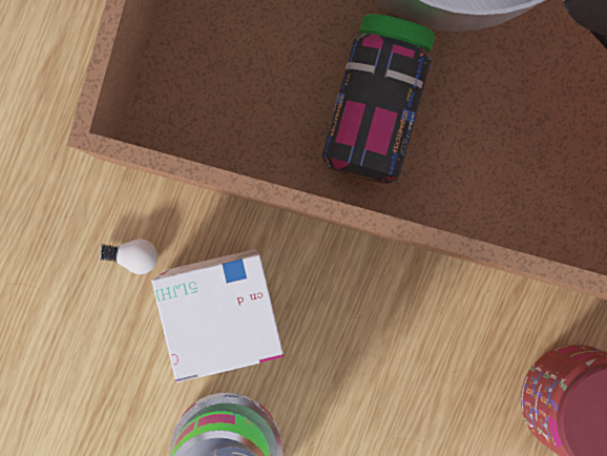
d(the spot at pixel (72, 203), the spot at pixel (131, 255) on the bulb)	0.07 meters
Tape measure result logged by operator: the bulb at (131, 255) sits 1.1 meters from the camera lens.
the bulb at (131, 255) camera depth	1.1 meters
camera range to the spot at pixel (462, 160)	1.13 meters
